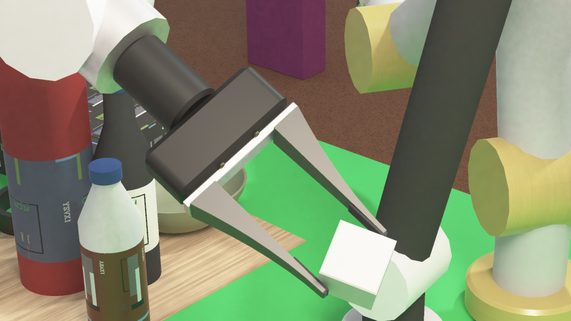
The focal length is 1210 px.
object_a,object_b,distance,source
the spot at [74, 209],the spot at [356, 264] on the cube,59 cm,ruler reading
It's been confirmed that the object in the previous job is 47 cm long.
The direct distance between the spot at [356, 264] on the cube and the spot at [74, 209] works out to 59 cm.
